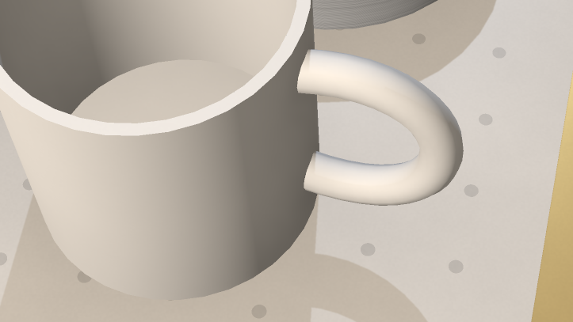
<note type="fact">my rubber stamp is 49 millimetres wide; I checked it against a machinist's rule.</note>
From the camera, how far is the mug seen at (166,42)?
Roughly 367 millimetres
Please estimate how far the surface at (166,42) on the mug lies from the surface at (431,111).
Roughly 98 millimetres
